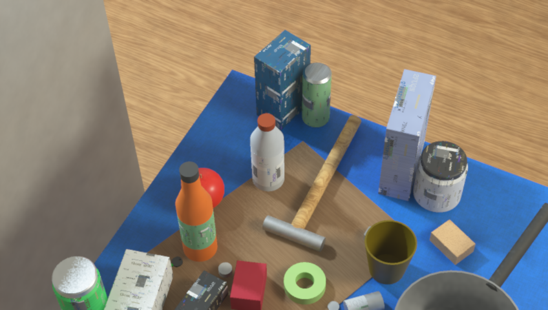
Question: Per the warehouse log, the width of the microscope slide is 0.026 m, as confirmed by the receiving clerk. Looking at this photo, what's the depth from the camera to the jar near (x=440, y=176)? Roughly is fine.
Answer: ~1.6 m

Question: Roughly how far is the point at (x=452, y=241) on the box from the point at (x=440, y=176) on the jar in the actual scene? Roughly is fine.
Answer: ~0.1 m

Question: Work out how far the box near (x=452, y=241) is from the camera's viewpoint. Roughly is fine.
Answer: ~1.6 m

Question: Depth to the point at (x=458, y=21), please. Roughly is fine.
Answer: ~2.9 m

